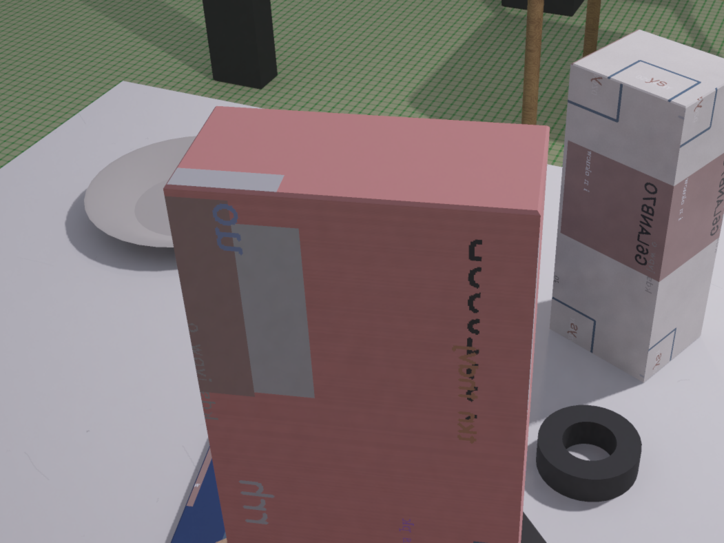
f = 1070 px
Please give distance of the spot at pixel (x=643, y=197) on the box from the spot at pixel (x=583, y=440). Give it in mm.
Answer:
roughly 153mm
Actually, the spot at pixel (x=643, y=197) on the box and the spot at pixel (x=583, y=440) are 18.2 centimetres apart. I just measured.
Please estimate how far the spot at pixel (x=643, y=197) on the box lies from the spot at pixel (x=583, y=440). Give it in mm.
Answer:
It's 182mm.
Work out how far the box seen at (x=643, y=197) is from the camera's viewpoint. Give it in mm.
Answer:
It's 740mm away.
